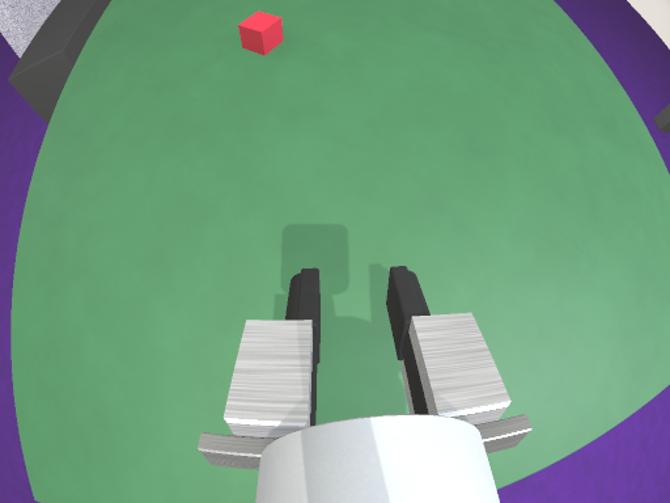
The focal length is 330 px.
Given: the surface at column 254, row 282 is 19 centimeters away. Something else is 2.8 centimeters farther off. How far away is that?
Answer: 21.8 centimeters
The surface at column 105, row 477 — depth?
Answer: 14.3 centimeters
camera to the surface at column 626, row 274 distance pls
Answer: 20.7 centimeters
